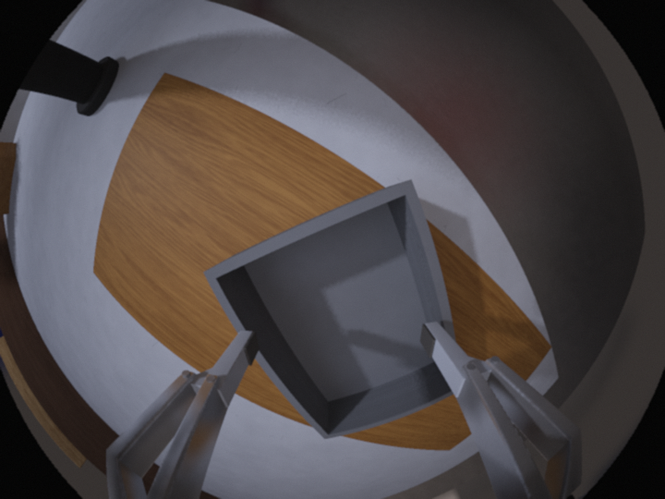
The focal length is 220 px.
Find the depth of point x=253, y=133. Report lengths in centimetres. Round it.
15
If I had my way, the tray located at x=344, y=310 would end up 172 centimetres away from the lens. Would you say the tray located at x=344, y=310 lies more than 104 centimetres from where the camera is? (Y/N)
N.
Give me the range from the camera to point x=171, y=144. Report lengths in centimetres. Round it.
15
